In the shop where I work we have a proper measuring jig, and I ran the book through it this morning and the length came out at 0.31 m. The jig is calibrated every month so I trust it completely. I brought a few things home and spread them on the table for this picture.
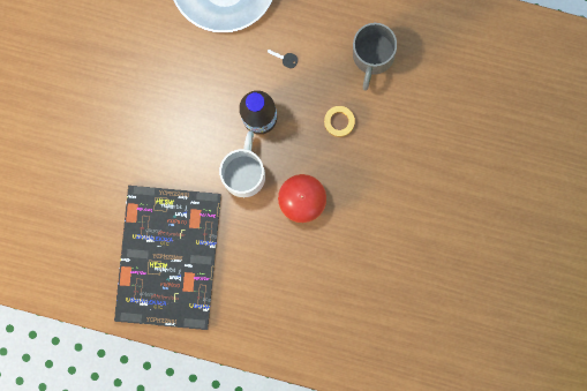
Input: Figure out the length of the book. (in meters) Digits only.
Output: 0.31
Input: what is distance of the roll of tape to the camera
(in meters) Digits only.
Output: 5.07
